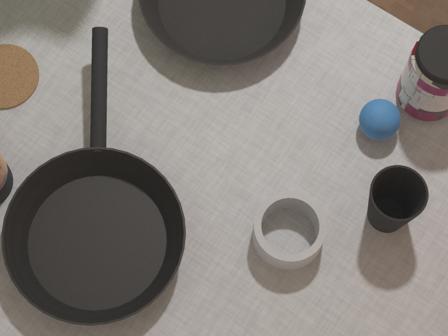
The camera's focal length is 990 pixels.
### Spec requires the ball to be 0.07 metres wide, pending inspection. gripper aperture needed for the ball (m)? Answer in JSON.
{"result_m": 0.06}

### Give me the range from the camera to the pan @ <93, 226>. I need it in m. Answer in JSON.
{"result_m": 1.34}

